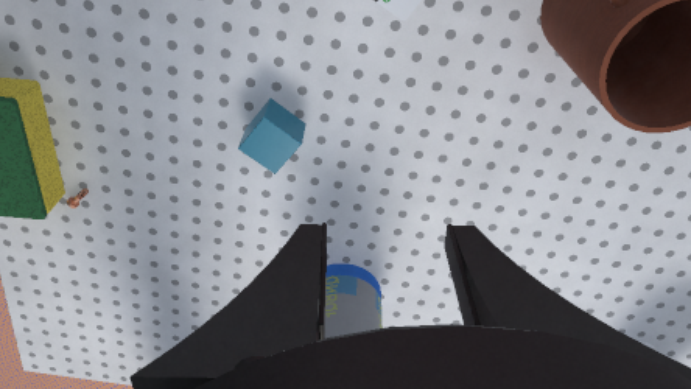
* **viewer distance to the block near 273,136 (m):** 0.378
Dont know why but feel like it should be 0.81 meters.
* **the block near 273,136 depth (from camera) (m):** 0.378
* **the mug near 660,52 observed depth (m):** 0.334
